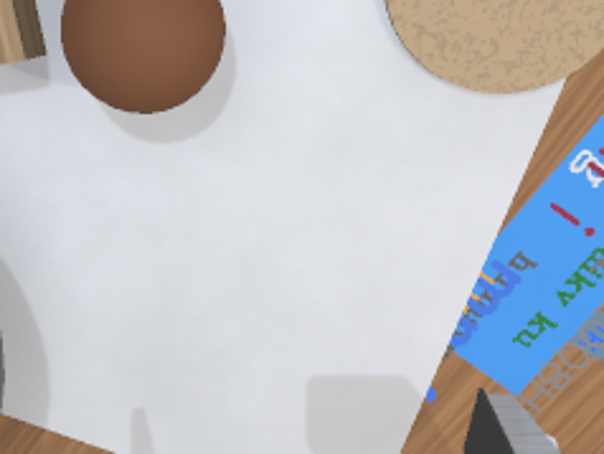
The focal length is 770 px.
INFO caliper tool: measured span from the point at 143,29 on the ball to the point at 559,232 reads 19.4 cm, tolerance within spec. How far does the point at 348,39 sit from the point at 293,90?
3 cm

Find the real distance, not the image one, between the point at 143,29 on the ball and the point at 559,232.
19.4 cm

